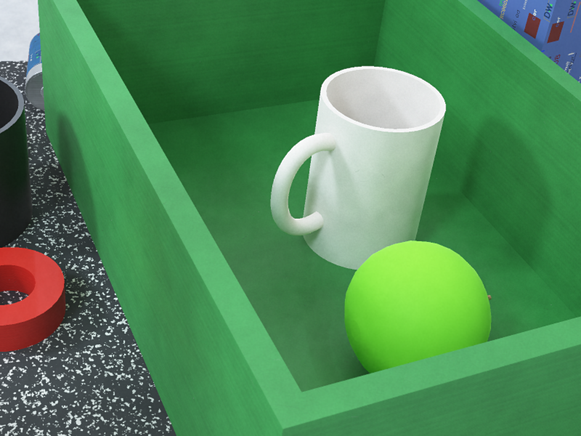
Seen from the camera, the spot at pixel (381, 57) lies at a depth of 717mm.
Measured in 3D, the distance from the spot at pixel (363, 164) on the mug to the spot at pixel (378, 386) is 206mm.
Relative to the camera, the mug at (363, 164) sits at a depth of 530mm.
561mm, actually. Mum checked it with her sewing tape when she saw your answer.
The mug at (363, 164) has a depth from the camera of 561mm.
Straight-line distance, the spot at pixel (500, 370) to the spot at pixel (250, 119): 398mm.
